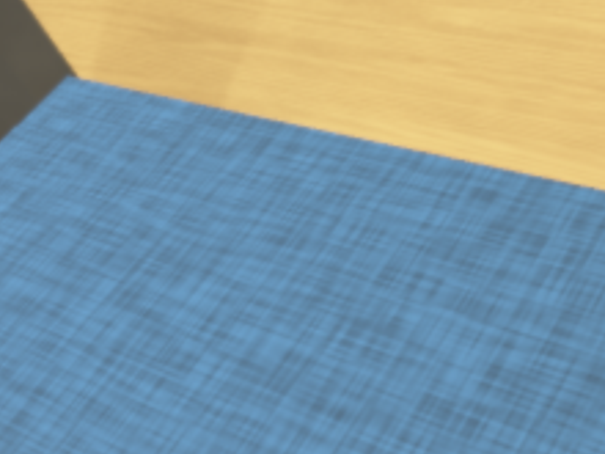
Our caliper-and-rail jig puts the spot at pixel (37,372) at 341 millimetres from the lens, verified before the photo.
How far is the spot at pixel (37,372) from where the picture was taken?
According to the information above, 341 millimetres.
